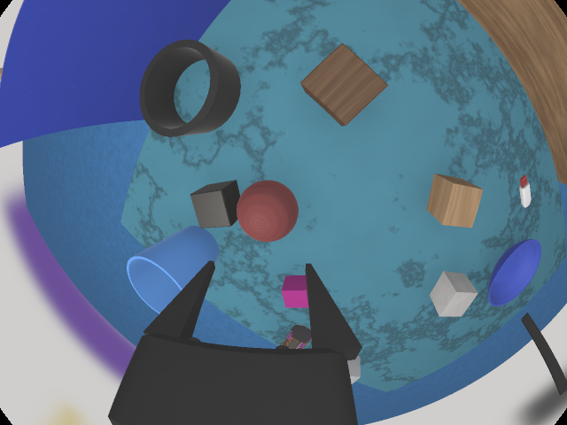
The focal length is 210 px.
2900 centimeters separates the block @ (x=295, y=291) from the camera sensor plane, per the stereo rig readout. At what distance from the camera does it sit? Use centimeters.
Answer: That 2900 centimeters doesn't fit this picture. I'd estimate 22.8 centimeters.
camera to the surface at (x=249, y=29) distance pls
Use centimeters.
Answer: 15.7 centimeters
